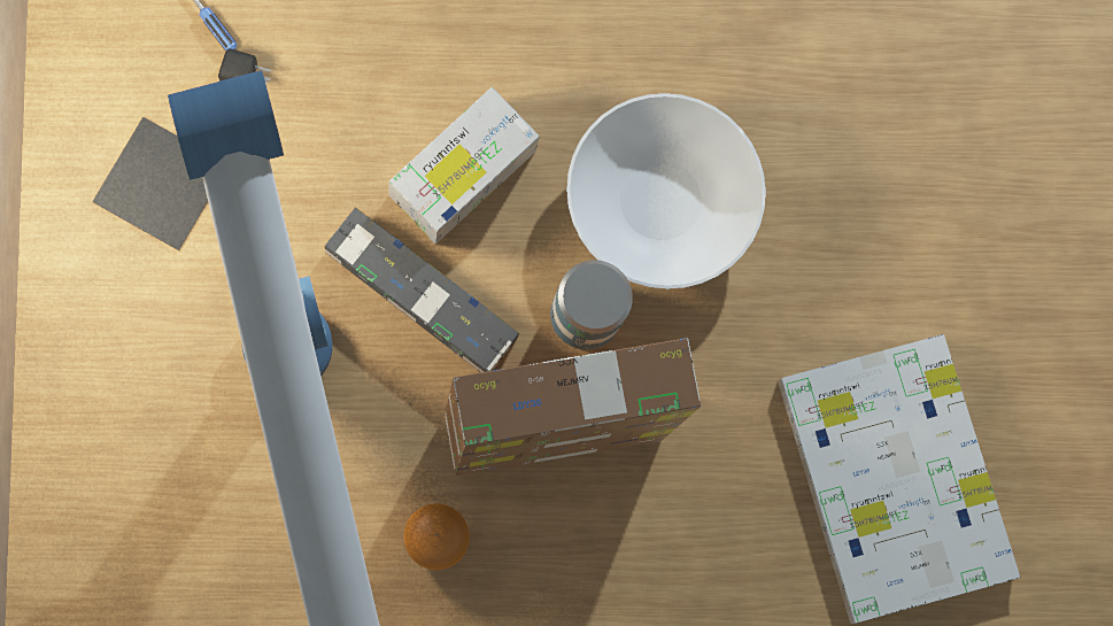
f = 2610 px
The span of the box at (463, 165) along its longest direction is 0.14 metres.
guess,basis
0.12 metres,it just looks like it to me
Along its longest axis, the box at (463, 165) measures 0.14 metres.
